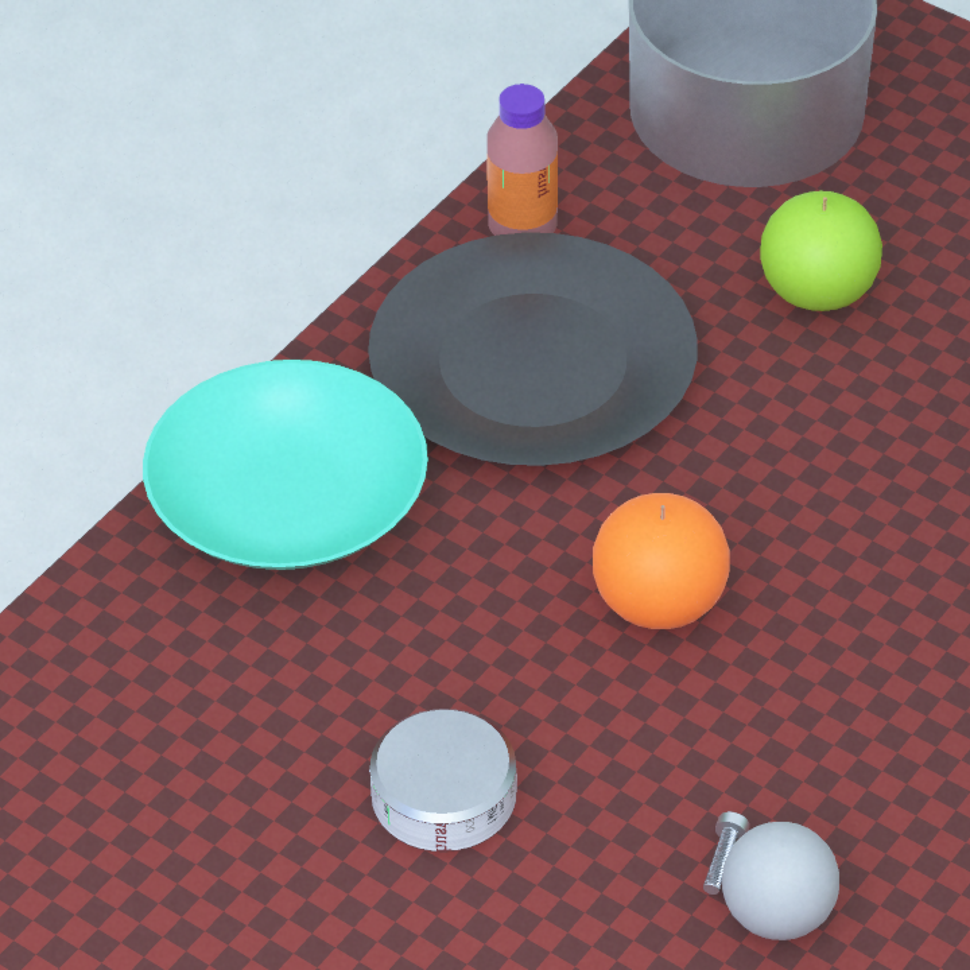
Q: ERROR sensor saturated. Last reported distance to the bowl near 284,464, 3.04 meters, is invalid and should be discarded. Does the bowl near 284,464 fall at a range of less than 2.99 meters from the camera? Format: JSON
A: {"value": true}
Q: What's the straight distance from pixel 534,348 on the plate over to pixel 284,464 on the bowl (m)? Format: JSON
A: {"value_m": 0.19}
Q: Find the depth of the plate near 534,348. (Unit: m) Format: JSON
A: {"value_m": 2.4}
